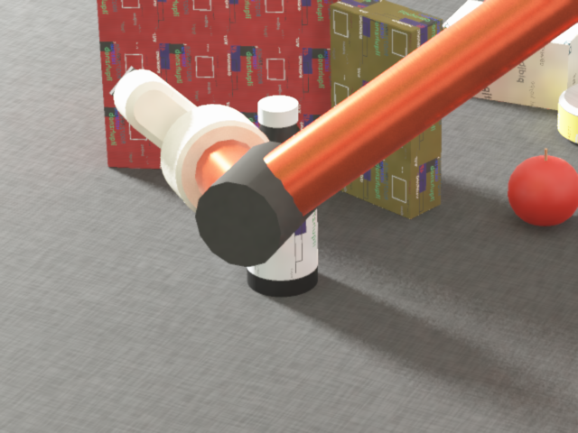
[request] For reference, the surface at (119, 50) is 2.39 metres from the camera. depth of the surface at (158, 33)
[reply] Relative to the camera, the surface at (158, 33) sits at a depth of 2.37 metres.
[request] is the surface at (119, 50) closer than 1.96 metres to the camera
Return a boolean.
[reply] false
